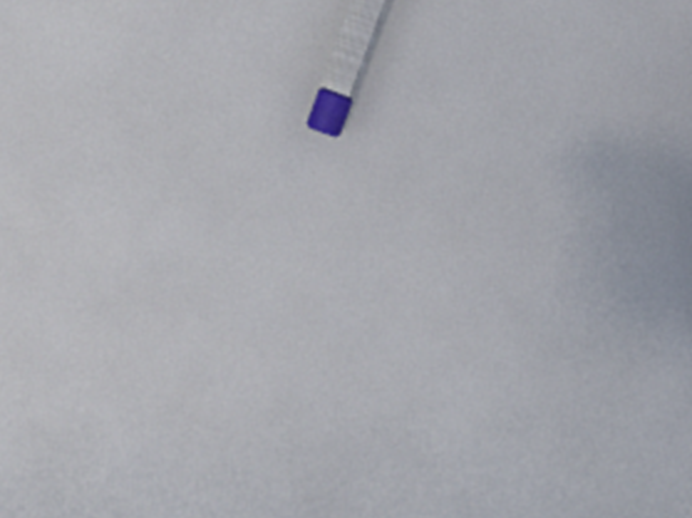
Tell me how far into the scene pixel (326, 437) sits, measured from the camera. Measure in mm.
345 mm

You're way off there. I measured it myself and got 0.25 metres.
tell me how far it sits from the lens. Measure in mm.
250 mm

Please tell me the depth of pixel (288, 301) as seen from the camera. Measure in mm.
240 mm

